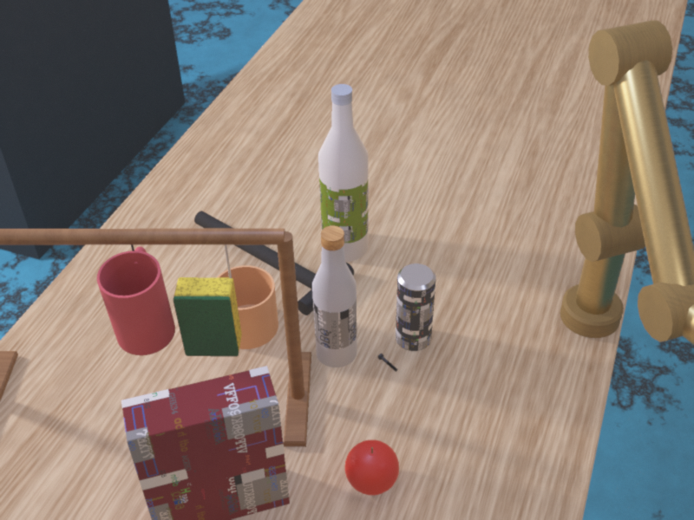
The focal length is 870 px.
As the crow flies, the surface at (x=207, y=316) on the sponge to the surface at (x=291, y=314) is 10.4 cm.
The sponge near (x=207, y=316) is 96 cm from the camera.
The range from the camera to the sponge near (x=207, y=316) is 96 cm.
